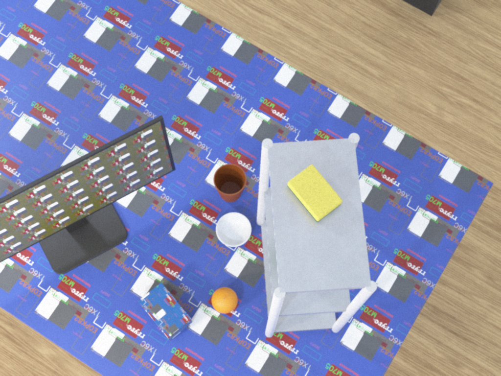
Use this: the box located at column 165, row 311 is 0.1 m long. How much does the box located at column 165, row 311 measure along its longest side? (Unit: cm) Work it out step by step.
True size ~ 10.0 cm (from the question)
There's nothing to calculate: the length is 10.0 cm.
